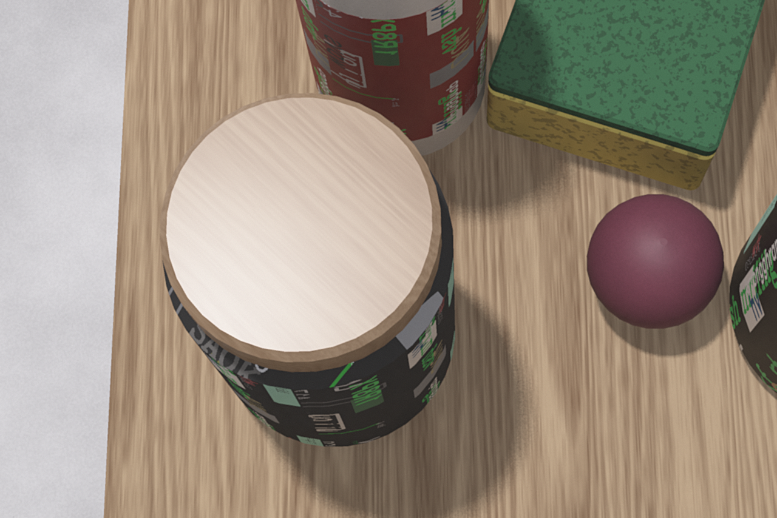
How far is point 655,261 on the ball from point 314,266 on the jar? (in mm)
approx. 118 millimeters

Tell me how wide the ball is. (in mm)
approx. 39 millimeters

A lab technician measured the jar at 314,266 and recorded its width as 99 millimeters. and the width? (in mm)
99 millimeters

